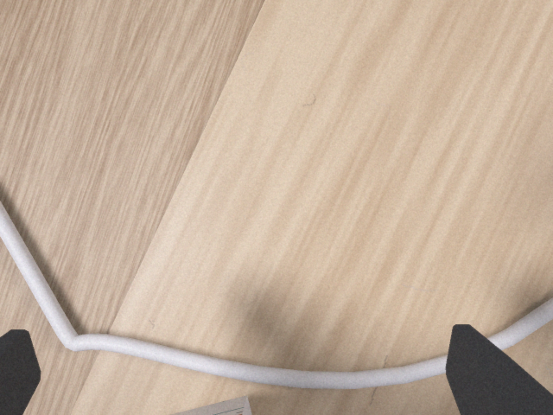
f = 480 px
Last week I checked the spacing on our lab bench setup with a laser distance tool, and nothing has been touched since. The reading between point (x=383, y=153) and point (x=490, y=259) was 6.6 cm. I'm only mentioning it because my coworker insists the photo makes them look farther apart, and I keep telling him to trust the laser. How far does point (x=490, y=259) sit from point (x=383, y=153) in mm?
66
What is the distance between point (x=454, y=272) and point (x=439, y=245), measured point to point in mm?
14
